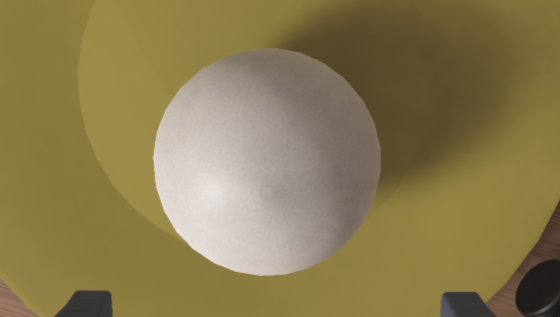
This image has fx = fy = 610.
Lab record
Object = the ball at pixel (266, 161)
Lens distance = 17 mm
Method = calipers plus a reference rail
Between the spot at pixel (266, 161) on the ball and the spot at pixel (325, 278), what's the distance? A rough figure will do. Straight line: 10 centimeters.
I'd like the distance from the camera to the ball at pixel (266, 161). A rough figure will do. That 17 mm doesn't fit this picture. I'd estimate 17 centimeters.
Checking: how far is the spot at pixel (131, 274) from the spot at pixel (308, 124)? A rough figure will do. Close to 12 centimeters.
